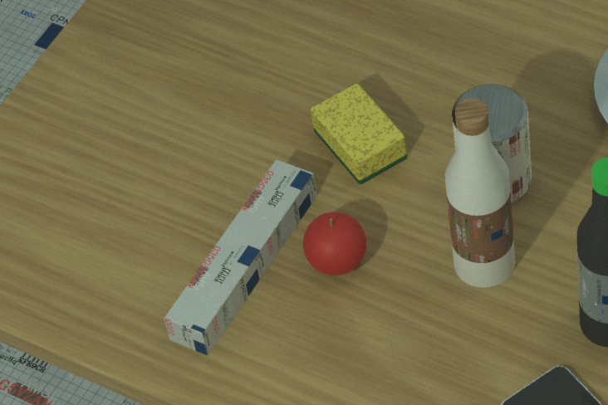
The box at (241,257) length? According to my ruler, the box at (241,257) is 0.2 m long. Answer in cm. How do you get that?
Real size = 20.0 cm (as stated)
There's nothing to calculate: the length is 20.0 cm.
